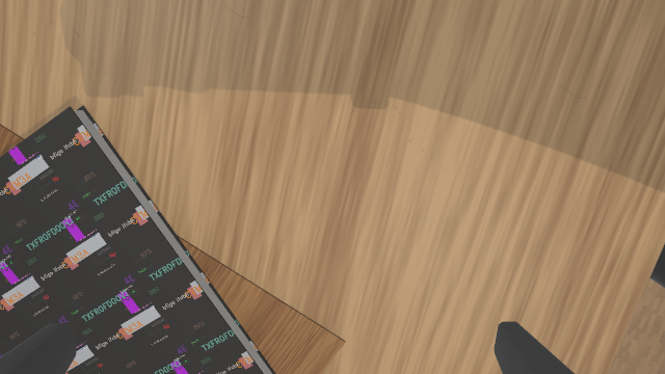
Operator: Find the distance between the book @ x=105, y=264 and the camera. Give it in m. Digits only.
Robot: 0.264
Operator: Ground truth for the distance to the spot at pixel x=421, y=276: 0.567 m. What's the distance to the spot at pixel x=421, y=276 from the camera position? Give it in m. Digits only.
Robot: 0.567
